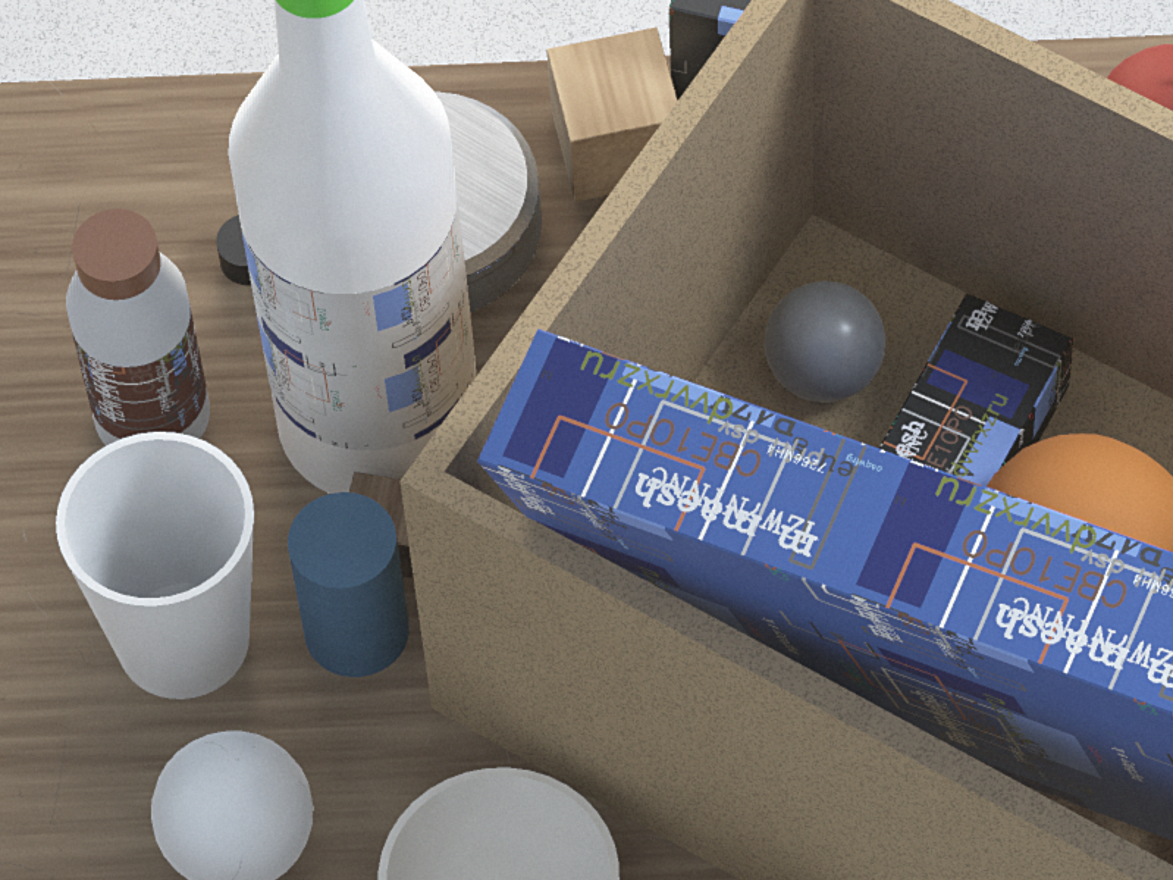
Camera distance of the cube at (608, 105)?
1.89 m
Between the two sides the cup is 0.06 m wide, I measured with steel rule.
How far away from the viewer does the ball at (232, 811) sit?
1.64 m
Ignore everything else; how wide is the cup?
0.06 m
